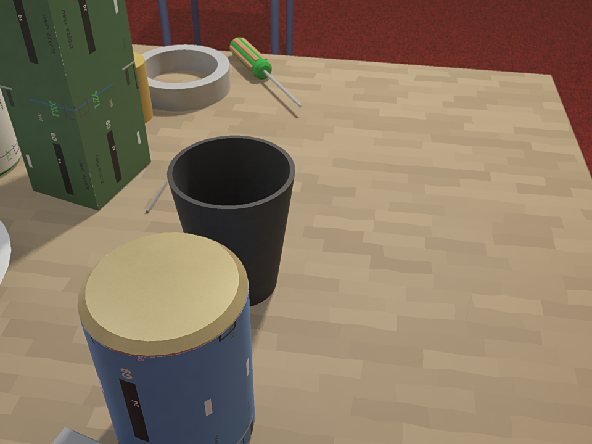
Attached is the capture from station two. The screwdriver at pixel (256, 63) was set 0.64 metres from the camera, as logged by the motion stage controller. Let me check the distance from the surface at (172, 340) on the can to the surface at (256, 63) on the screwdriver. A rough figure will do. around 0.45 metres
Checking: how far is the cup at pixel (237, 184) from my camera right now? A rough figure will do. around 0.41 metres
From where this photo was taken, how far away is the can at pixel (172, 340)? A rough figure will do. around 0.25 metres
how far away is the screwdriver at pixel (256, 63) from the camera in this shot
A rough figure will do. 0.64 metres
